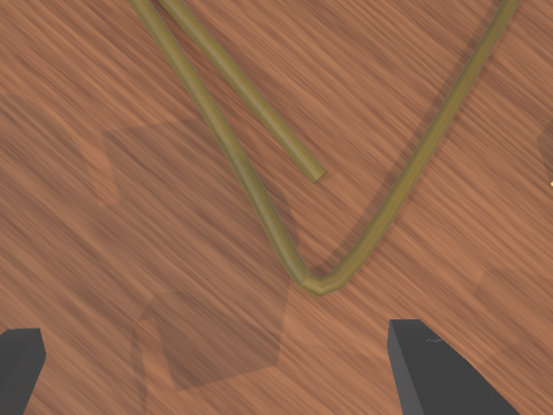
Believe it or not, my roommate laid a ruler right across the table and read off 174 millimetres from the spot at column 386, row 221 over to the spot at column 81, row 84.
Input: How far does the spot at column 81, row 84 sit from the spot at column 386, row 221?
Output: From what you told me, 174 millimetres.
